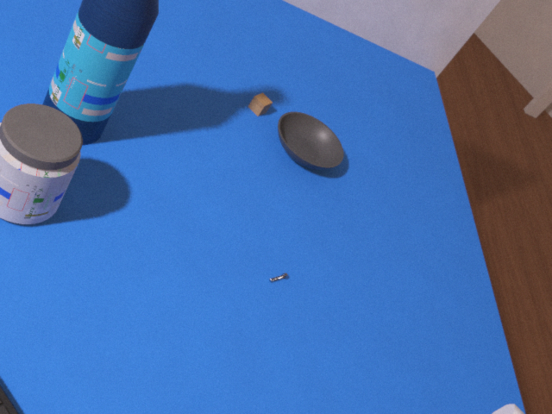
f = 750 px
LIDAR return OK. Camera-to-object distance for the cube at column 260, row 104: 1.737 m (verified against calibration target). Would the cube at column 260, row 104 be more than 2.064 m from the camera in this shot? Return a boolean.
false

